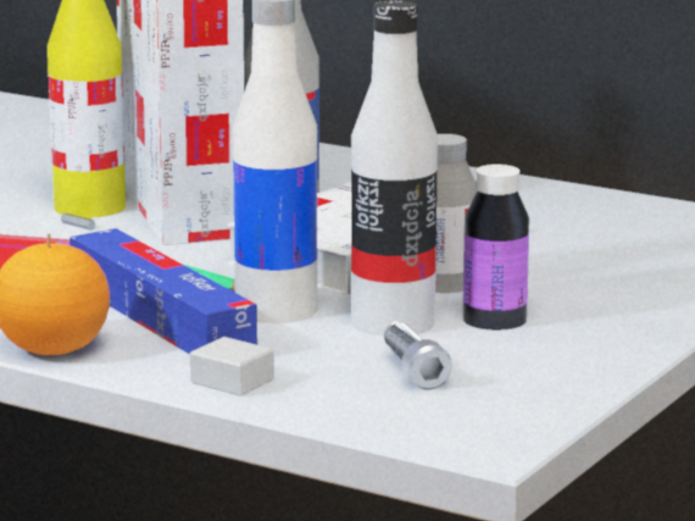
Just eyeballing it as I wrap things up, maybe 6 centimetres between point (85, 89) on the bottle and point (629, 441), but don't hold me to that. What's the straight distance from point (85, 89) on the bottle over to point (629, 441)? It comes to 62 centimetres.
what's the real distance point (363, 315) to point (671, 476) Straight line: 59 centimetres.
